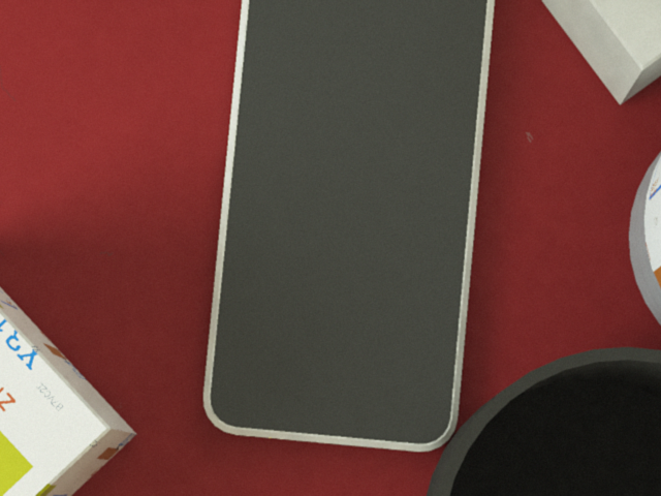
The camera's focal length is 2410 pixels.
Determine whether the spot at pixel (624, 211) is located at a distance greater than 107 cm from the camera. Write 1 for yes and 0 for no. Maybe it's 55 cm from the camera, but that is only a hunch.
0
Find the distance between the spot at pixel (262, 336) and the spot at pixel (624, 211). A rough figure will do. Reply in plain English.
Roughly 11 cm in a straight line.
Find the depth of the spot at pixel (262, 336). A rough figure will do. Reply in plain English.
Estimated at 67 cm.
